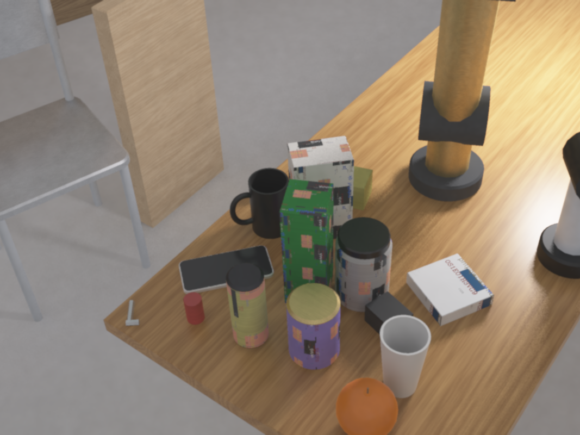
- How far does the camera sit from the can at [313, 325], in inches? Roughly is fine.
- 41 in
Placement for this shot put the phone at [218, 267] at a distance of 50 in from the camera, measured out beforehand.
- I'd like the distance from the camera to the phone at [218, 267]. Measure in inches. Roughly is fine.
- 50 in
